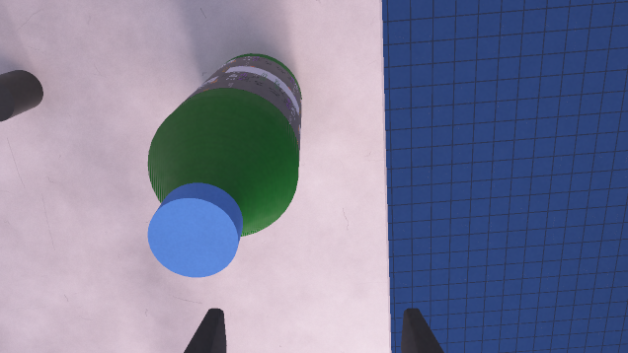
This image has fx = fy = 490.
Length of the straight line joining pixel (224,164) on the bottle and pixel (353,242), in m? 0.234 m.
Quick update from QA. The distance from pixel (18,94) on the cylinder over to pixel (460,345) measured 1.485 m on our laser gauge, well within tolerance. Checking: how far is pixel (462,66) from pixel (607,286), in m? 0.819 m.
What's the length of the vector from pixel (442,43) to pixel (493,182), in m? 0.405 m.
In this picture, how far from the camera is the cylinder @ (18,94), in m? 0.323 m.
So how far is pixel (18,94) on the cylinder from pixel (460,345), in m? 1.485 m.
